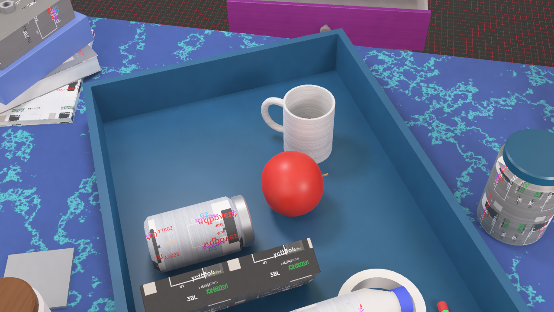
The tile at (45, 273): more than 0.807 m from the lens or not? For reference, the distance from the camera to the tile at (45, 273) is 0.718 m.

No.

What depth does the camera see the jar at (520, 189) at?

0.66 m.

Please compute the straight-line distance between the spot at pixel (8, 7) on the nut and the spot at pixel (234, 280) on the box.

0.551 m.

